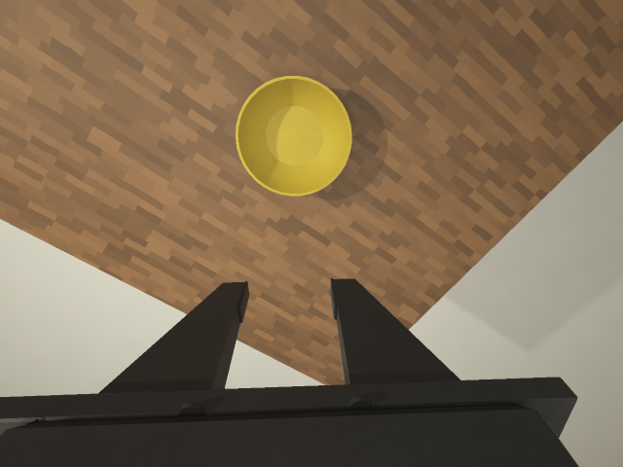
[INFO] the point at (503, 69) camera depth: 381mm
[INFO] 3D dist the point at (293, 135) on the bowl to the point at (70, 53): 266mm
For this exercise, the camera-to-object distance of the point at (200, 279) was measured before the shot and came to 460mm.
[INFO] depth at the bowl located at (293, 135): 381mm
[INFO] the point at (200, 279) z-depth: 460mm
